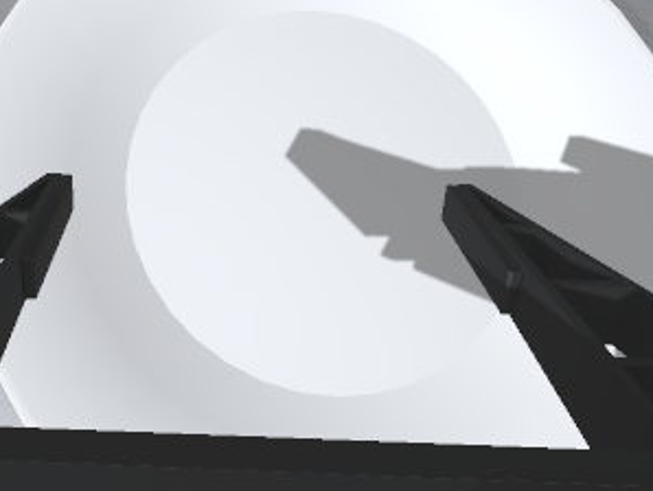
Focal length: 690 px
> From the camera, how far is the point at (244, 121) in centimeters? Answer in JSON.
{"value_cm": 22}
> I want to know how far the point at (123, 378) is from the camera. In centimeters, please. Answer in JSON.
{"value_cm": 19}
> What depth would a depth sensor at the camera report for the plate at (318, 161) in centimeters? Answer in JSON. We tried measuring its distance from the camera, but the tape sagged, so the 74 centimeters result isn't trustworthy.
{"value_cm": 22}
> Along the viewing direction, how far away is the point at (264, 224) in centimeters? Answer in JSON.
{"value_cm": 21}
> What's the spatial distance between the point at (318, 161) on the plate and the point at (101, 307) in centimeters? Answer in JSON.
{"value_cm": 8}
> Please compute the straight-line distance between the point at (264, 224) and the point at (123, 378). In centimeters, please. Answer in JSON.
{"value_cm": 6}
